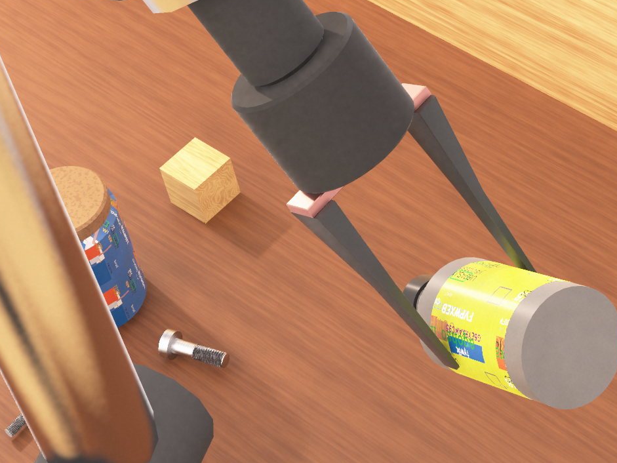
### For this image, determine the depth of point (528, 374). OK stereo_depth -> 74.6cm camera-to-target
74.6cm.

